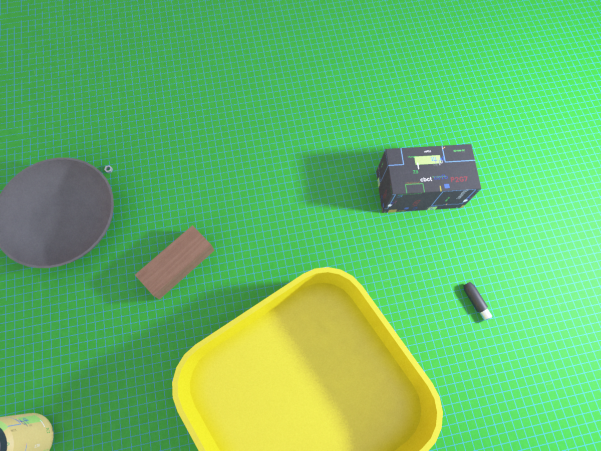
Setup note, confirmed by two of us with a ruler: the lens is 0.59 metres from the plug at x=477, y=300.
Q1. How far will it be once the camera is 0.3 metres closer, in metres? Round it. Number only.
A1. 0.29

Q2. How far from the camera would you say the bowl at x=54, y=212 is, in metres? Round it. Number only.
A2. 0.63

